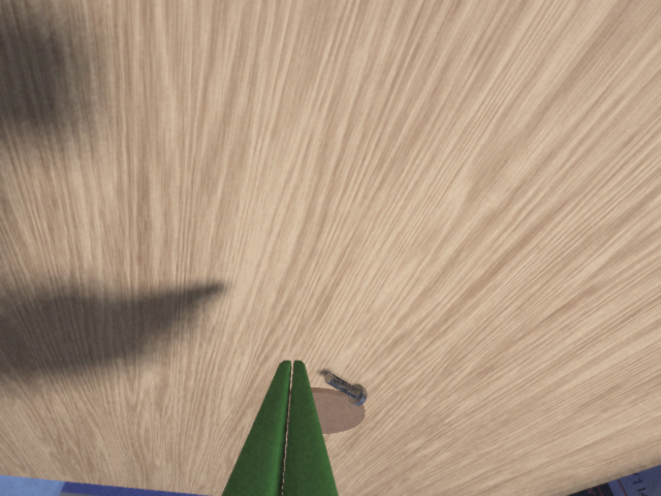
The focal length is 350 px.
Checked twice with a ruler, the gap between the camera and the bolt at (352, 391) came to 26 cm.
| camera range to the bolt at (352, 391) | 26 cm |
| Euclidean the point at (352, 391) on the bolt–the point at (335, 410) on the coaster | 4.9 cm |
